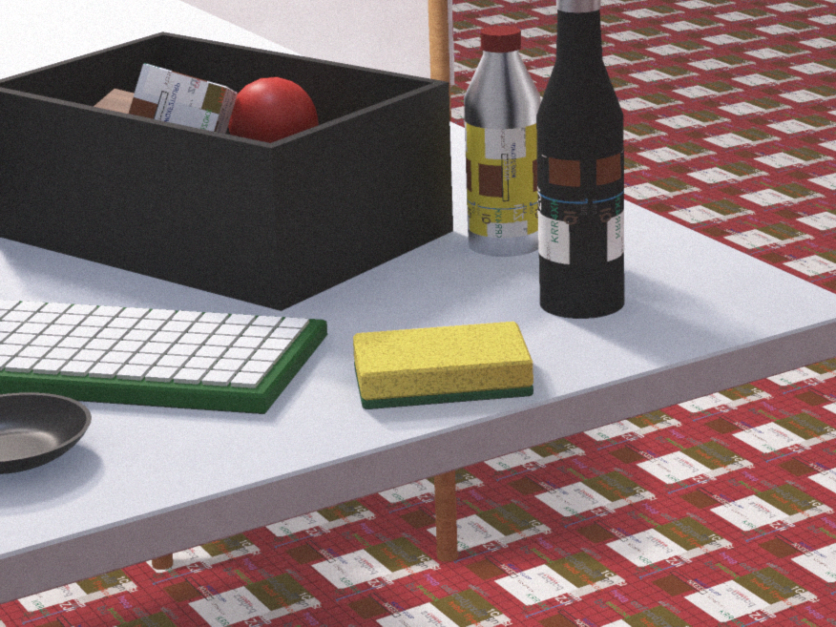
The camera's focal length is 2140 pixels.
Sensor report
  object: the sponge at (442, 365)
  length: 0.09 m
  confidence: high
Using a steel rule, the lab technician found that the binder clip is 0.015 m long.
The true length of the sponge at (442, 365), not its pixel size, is 0.09 m.
